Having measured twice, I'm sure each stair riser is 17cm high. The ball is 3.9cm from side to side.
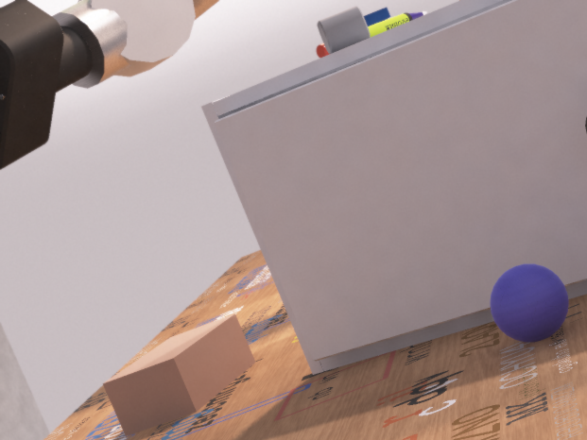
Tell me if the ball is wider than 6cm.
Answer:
No.
